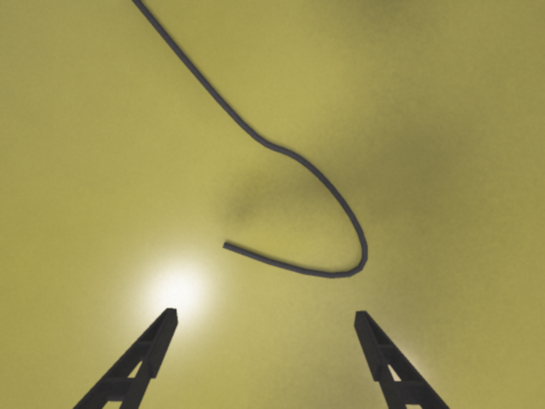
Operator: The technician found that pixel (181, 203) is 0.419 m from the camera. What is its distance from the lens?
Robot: The stated value is 0.419 m.
